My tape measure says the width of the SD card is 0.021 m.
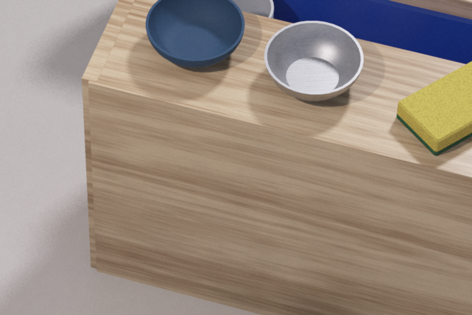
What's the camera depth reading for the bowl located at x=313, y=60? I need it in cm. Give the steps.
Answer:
Actual size ≈ 10.9 cm
Edges: (264, 60), (363, 60)
Size in pixels = 363 - 264 = 99 px
Focal length ≈ 2270 px
Depth = focal length × actual size / size in pixels = 2270 × 10.9 / 99 = 249.9 cm
